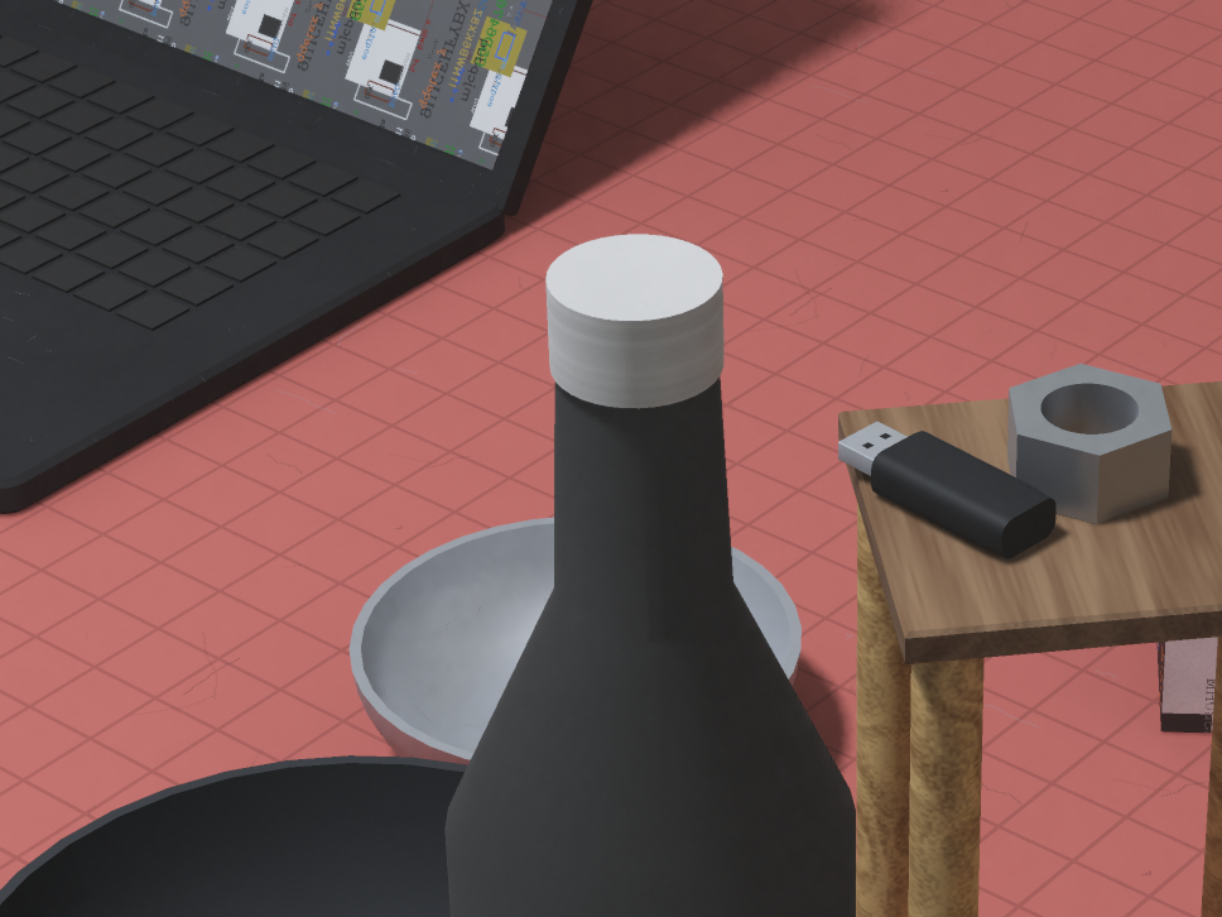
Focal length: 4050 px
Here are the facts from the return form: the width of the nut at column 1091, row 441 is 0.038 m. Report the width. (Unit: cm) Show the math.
Actual size ≈ 3.8 cm (given)
No estimate is needed, so the answer is 3.8 cm.
